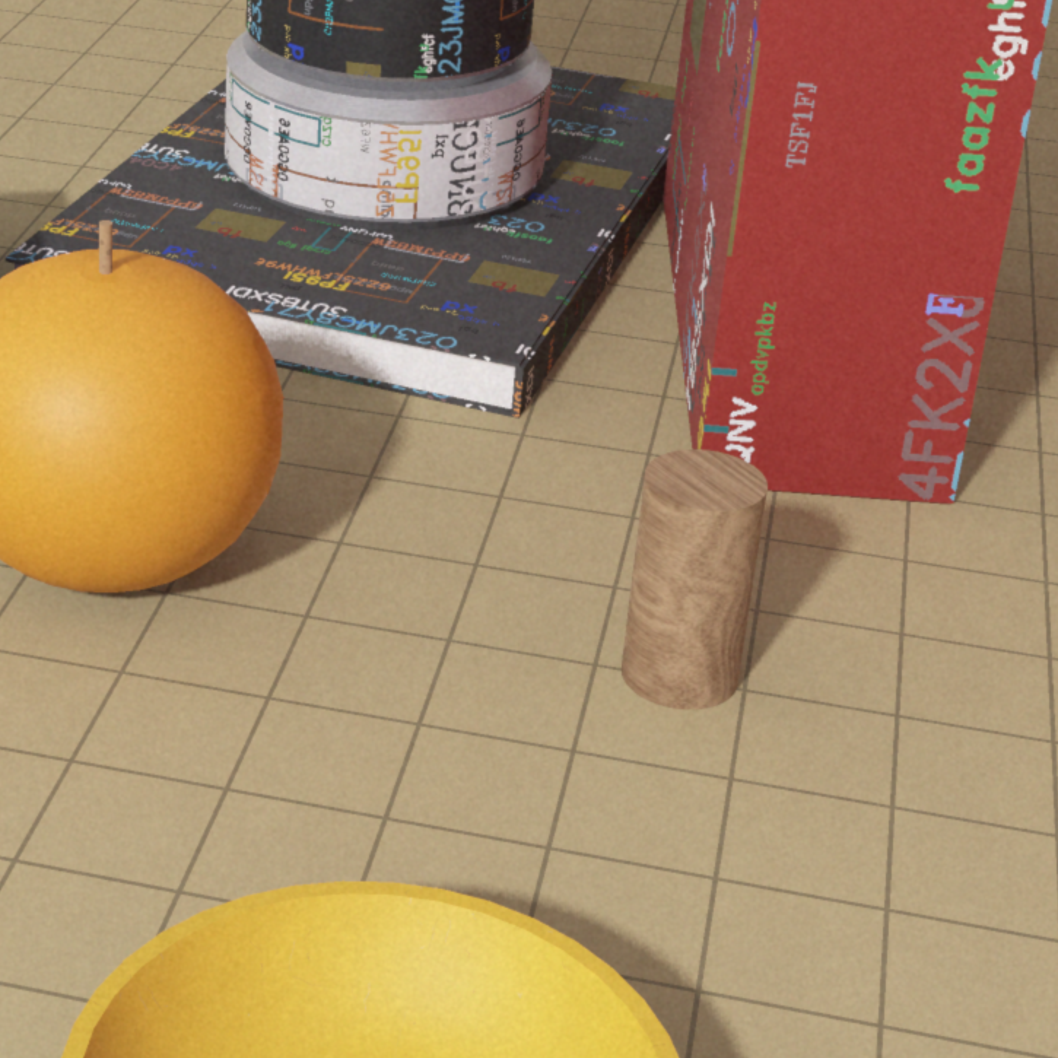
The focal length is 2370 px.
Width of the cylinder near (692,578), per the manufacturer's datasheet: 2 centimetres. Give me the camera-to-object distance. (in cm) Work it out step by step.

Actual size = 2.0 cm, as given
Endpoints: (633, 571), (752, 588)
Size in the image = √((752 - 633)² + (588 - 571)²) = 120 px
Distance from the camera = focal length × actual size / size in the image = 2370 × 2.0 / 120 = 39.5 cm
